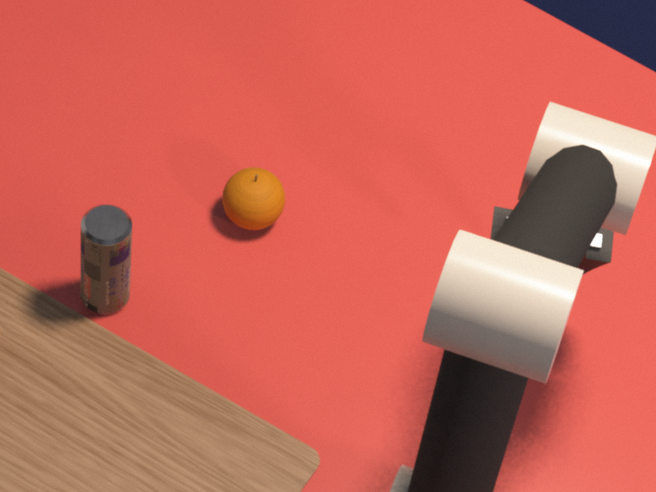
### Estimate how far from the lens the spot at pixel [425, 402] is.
2.36 m.

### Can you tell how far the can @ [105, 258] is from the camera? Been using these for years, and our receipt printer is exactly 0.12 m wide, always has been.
2.3 m.

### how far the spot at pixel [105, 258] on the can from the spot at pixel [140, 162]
0.24 m.

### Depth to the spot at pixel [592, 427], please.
2.36 m.

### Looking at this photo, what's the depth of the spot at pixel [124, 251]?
2.31 m.

